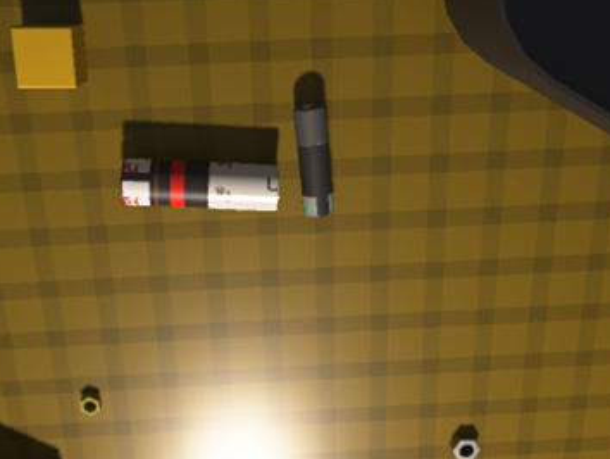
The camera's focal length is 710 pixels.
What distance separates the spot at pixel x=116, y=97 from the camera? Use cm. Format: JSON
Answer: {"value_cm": 32}
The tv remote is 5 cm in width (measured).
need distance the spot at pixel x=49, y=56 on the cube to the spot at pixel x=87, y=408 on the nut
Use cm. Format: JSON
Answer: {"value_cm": 18}
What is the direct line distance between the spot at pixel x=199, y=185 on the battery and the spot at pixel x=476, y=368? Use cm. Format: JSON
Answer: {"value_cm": 18}
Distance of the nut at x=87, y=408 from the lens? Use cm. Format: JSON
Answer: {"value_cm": 37}
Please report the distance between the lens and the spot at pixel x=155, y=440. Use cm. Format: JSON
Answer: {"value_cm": 38}
